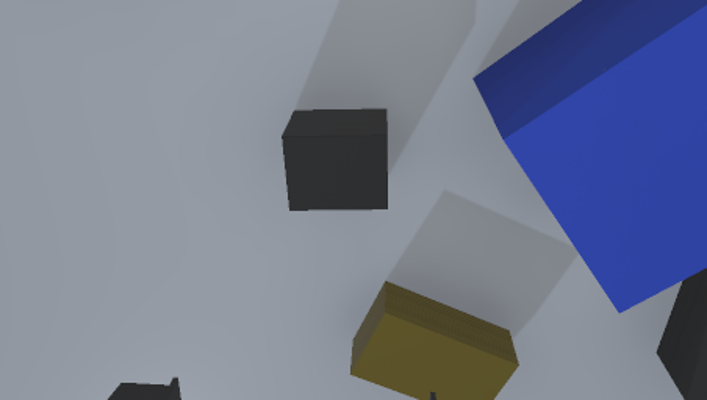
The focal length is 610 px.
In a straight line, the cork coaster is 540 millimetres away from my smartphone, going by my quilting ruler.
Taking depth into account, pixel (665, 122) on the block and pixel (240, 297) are 158 millimetres apart.
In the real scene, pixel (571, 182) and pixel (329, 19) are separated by 90 millimetres, point to point.
